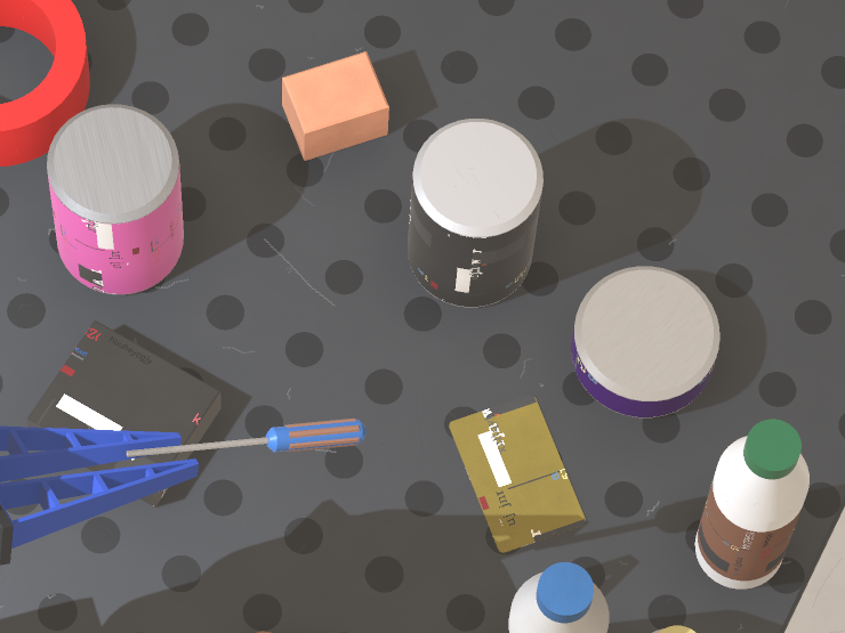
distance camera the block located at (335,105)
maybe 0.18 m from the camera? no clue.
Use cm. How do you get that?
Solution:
Real size ≈ 5.8 cm
Edges: (288, 120), (382, 91)
Size in pixels = sqrt((382 - 288)^2 + (120 - 91)^2) = 98 px
Focal length ≈ 3800 px
Depth = focal length * real size / size in pixels = 3800 * 5.8 / 98 = 224.9 cm
